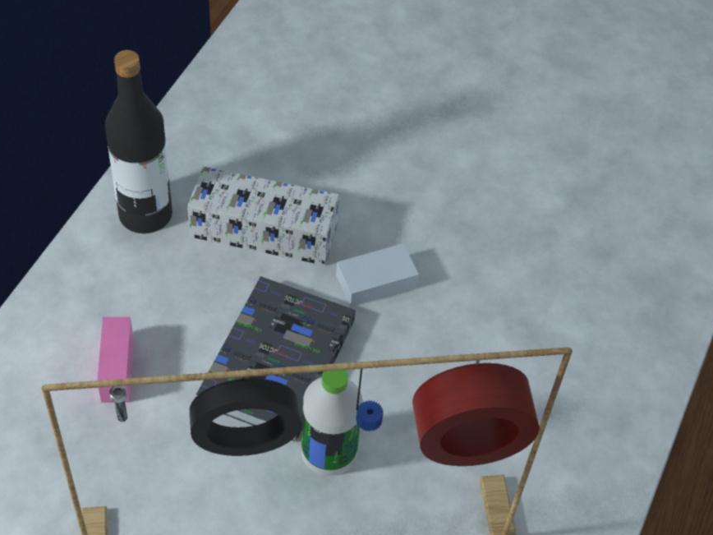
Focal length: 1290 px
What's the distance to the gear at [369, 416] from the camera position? 1.26m
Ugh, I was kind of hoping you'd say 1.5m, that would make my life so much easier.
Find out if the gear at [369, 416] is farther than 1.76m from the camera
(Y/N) N
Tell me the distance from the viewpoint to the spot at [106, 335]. 1.64m
